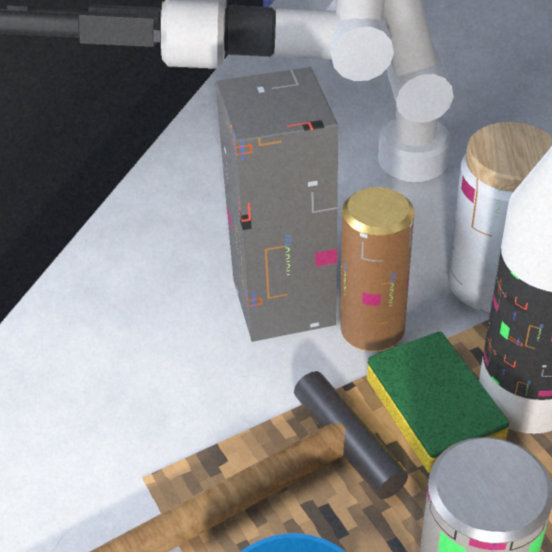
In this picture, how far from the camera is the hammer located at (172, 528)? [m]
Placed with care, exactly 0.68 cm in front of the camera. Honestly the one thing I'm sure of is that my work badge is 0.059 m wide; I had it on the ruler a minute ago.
That 0.68 cm doesn't fit this picture. I'd estimate 0.68 m.
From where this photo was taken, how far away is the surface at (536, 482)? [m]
0.592 m
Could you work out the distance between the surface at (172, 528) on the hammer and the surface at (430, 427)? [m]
0.195 m
